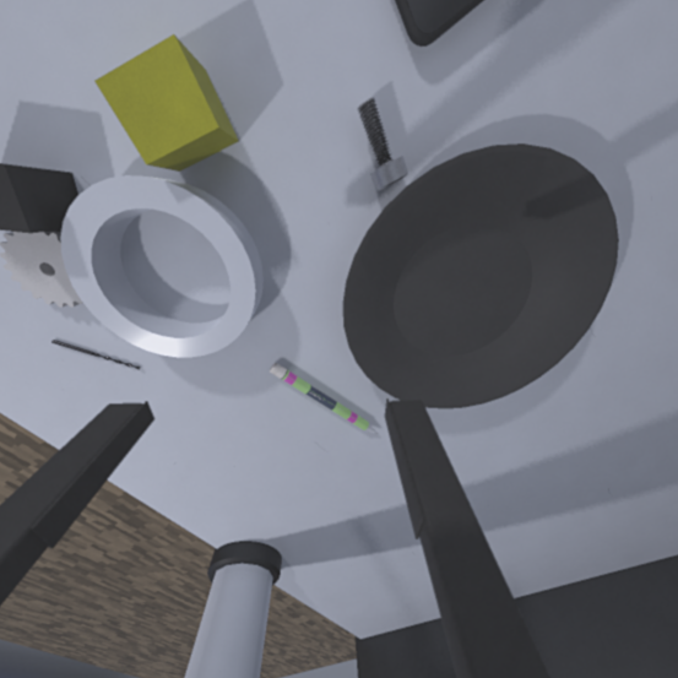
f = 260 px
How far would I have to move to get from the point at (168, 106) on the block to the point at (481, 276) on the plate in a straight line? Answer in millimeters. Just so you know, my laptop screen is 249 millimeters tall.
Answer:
Measured in 3D, the distance from the point at (168, 106) on the block to the point at (481, 276) on the plate is 193 millimeters.
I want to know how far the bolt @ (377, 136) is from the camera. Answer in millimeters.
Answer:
The bolt @ (377, 136) sits 137 millimeters from the camera.
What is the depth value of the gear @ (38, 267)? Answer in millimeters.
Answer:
The depth at the gear @ (38, 267) is 161 millimeters.
